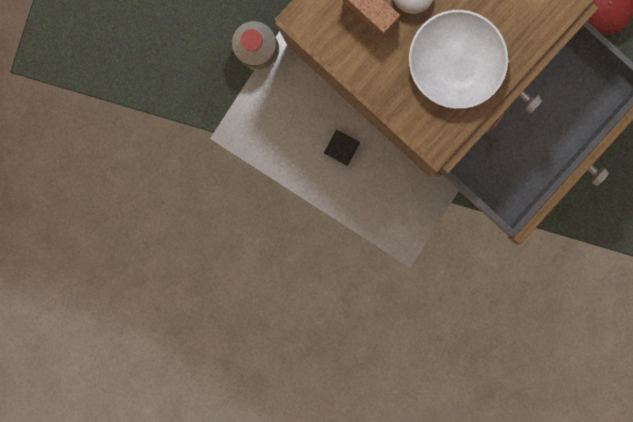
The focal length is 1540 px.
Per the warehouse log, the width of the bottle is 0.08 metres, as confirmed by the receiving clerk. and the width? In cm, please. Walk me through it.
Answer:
True size = 8.0 cm (from the question)
No estimate is needed, so the answer is 8.0 cm.
